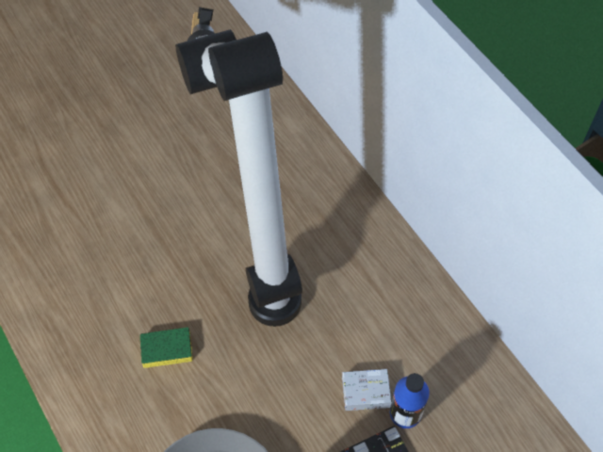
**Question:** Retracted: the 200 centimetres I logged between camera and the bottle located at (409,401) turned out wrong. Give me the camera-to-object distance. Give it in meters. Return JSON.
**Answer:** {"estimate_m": 1.51}

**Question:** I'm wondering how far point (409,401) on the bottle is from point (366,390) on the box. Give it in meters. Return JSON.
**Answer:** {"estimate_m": 0.12}

